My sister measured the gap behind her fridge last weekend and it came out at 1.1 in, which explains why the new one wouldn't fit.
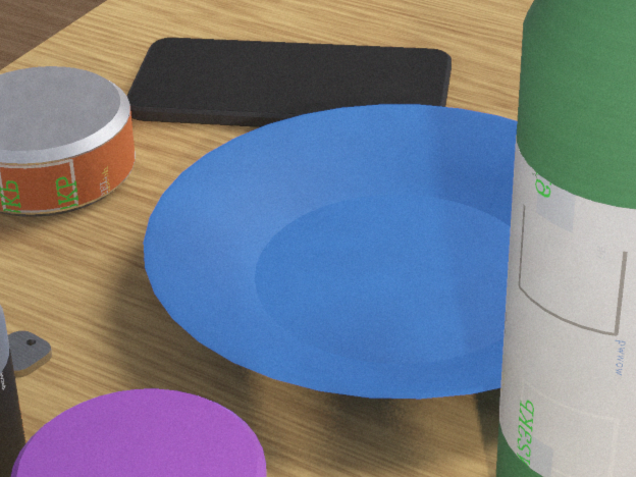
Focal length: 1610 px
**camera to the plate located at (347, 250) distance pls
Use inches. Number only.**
27.2

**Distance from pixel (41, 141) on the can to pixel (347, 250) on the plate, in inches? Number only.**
5.7

